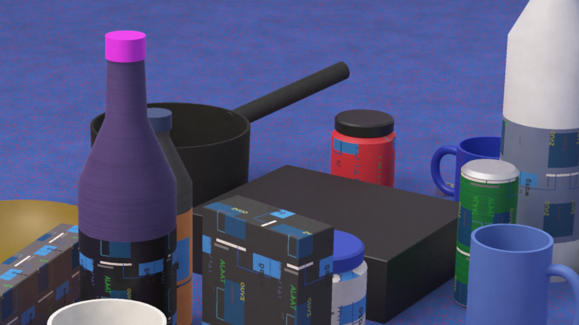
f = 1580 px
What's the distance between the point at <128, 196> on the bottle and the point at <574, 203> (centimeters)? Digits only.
51.3

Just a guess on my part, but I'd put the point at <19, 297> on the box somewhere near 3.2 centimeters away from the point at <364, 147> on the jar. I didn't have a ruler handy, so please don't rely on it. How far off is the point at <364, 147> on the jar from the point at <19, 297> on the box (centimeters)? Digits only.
52.9

